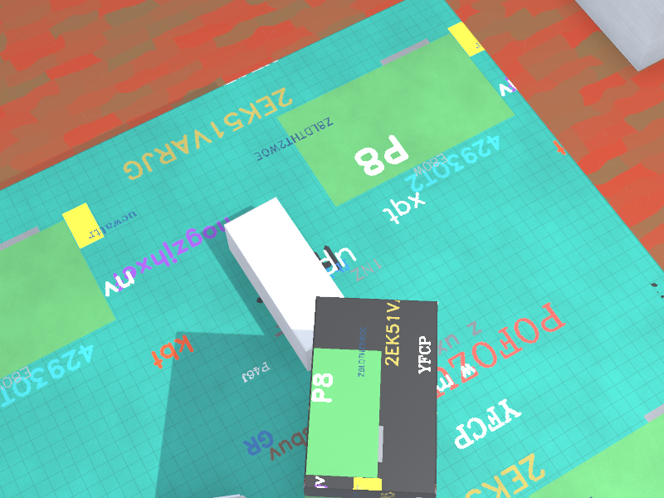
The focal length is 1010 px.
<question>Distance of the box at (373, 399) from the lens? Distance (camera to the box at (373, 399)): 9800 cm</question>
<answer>I think there's been a mix-up: it looks like 48.1 cm, not 9800 cm.</answer>
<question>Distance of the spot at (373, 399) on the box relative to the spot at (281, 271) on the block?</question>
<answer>Approximately 18.9 cm.</answer>
